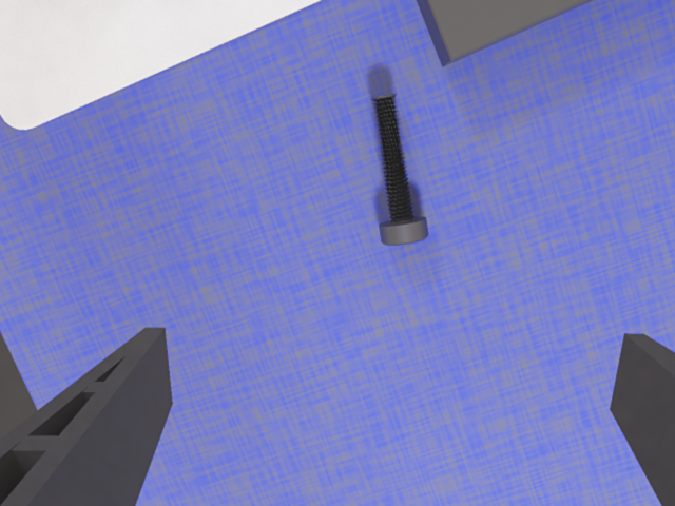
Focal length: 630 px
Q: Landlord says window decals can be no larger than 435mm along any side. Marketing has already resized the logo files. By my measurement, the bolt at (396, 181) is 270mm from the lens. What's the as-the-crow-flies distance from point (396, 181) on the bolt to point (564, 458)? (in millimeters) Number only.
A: 161
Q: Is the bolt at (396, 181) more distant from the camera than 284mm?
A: no
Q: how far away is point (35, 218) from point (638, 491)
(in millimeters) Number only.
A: 319
